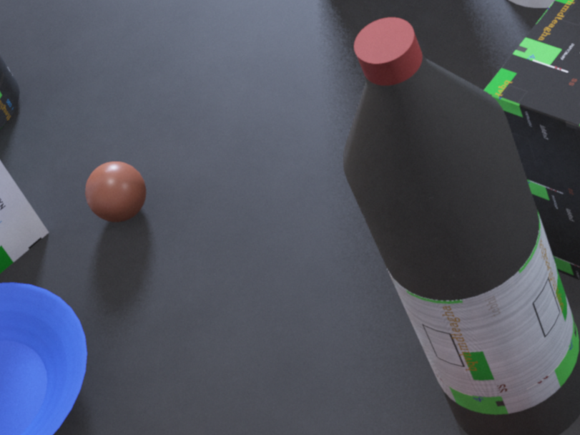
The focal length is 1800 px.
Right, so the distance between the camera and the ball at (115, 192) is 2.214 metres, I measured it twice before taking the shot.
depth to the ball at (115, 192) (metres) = 2.214
